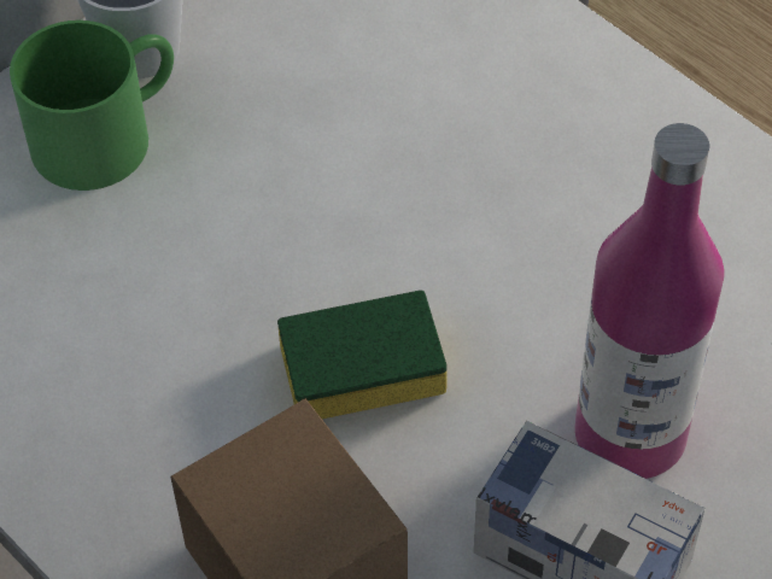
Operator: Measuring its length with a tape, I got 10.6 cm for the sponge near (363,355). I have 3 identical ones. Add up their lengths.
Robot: 31.8 cm.
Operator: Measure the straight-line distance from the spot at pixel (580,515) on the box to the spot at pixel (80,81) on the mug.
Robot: 53.5 cm.
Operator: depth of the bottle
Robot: 110 cm.
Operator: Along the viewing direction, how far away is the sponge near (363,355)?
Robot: 127.3 cm.
